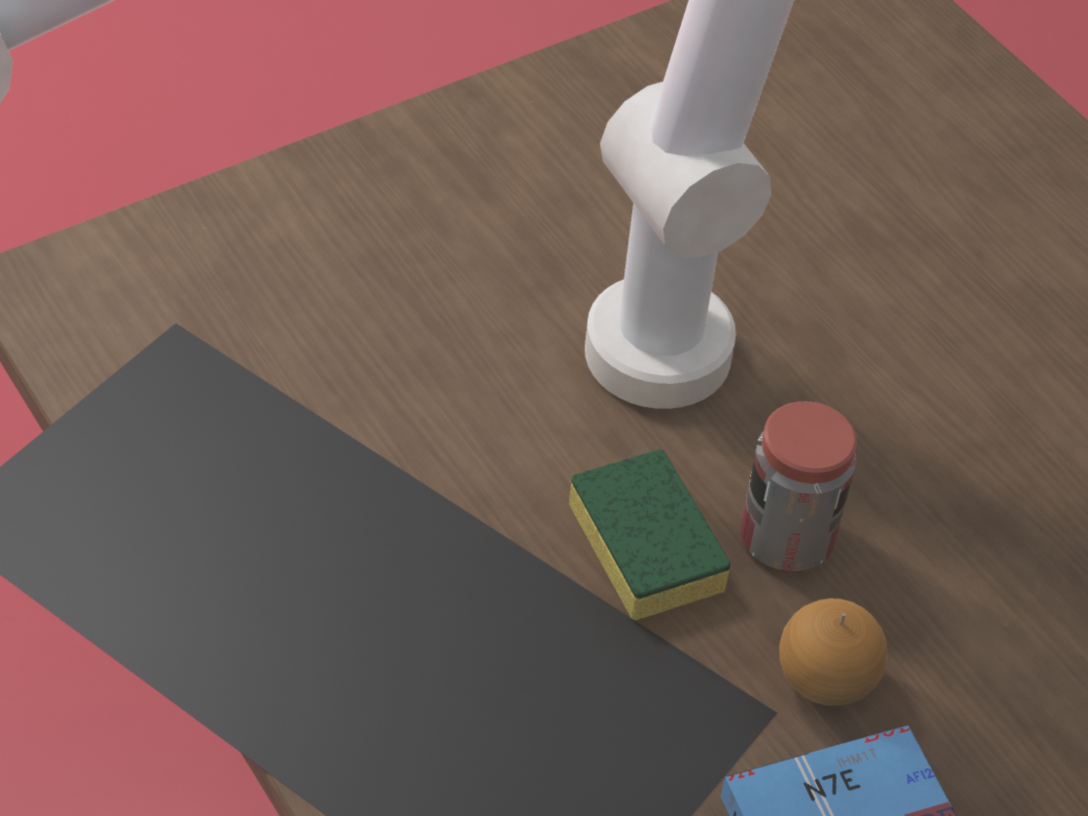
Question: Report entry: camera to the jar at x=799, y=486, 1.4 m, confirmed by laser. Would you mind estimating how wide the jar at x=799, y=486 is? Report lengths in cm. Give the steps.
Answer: Distance ≈ 140.0 cm (as stated)
Opposite edges: (751, 474), (846, 498)
Size in the image = √((846 - 751)² + (498 - 474)²) = 98 px
Focal length ≈ 2200 px
Real size = distance × size in the image / focal length = 140.0 × 98 / 2200 = 6.2 cm
